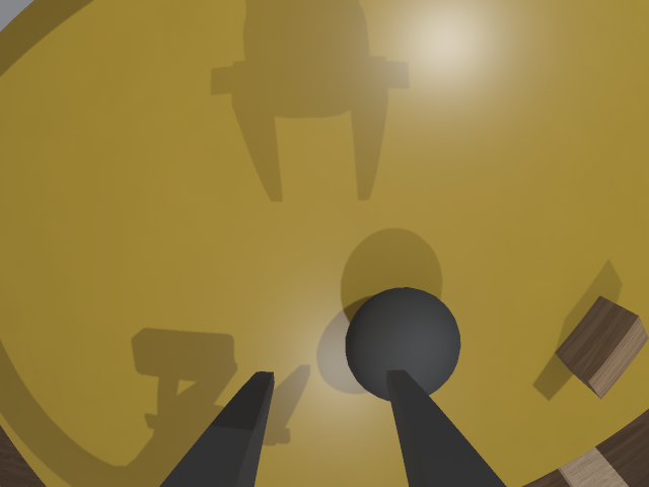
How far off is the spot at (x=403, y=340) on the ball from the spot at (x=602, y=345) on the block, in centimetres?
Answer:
Close to 17.6 cm.
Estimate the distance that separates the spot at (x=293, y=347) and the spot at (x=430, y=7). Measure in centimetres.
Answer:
About 24.7 cm, straight-line.
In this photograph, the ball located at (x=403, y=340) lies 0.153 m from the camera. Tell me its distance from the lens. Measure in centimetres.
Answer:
15.3 cm from the camera.
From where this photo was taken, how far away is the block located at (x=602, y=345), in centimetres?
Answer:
18.3 cm.
